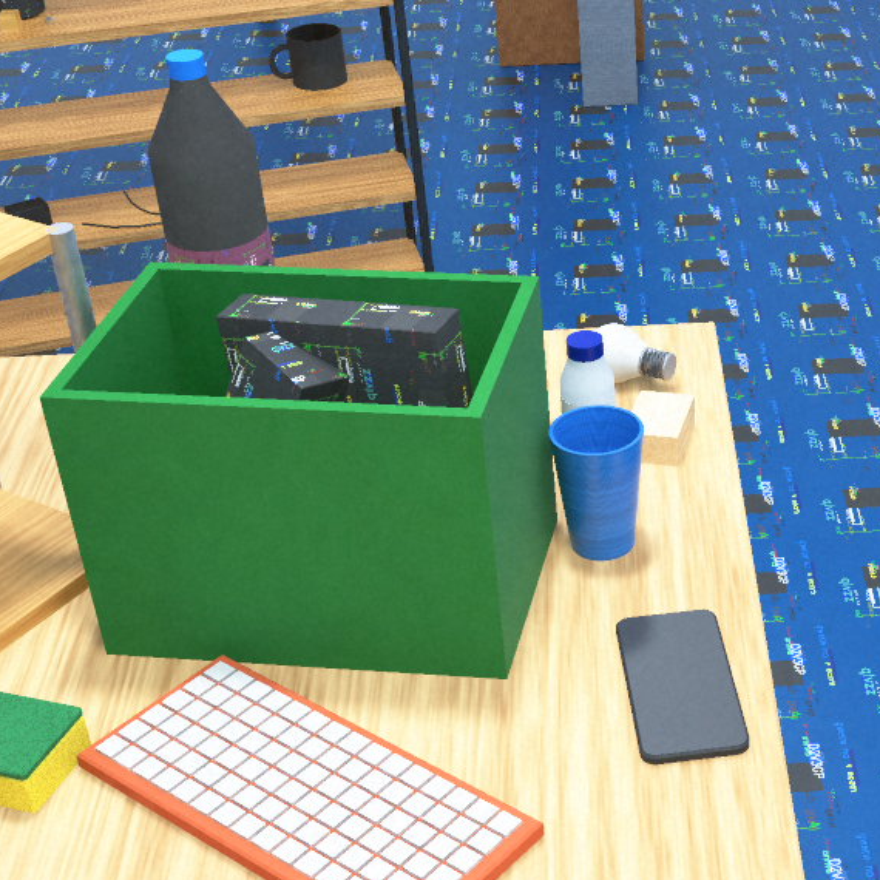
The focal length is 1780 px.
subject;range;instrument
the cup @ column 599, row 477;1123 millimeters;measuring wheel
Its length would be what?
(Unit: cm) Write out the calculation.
Distance from the camera ≈ 112.3 cm (as stated)
Edges: (595, 405), (595, 559)
Apparent span = 559 - 405 = 154 px
True span = distance from the camera × apparent span / focal length = 112.3 × 154 / 1780 = 9.7 cm
